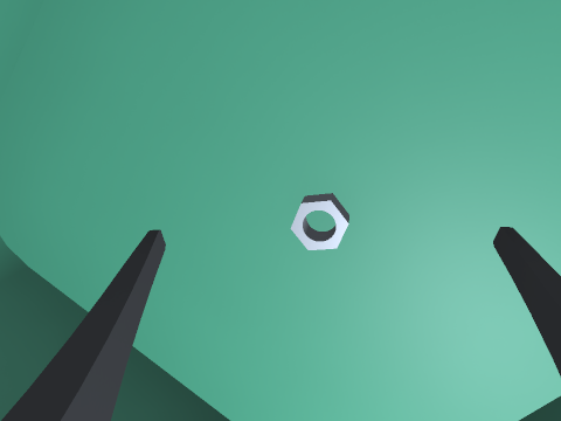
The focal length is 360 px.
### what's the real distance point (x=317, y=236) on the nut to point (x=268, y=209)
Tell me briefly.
Close to 2.3 cm.

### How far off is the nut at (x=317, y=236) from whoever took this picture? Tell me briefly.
The depth is 14.1 cm.

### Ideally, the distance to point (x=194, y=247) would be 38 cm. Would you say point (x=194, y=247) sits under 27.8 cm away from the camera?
yep

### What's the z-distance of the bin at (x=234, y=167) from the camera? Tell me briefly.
14.6 cm or so.

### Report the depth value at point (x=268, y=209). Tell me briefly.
Close to 14.8 cm.

